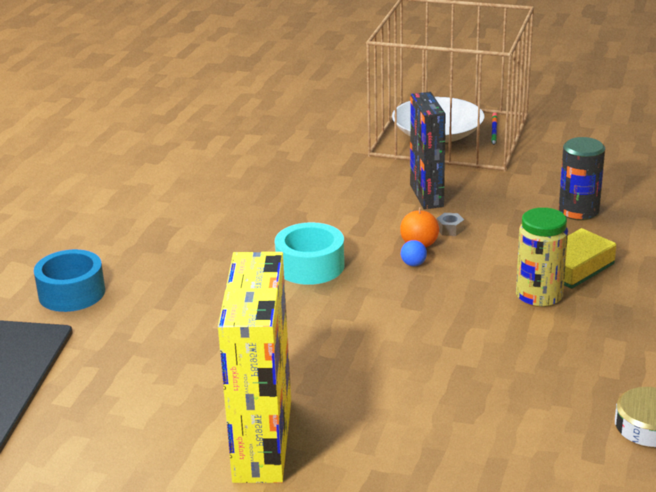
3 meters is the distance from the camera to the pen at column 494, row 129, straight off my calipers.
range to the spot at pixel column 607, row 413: 2.05 meters
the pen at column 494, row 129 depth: 3 meters
